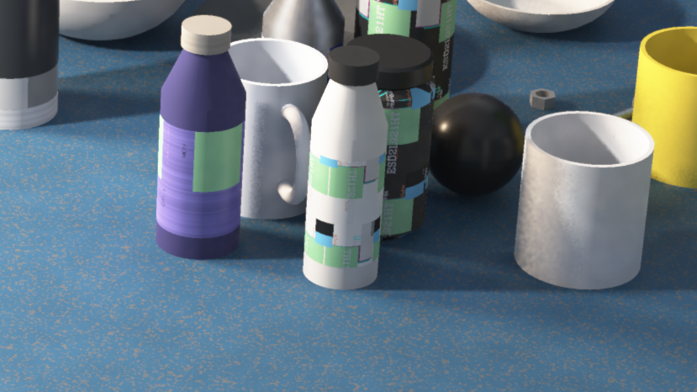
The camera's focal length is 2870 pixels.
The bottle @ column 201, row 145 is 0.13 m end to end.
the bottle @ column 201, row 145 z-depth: 1.48 m
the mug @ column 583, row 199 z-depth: 1.47 m
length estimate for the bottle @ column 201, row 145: 0.13 m
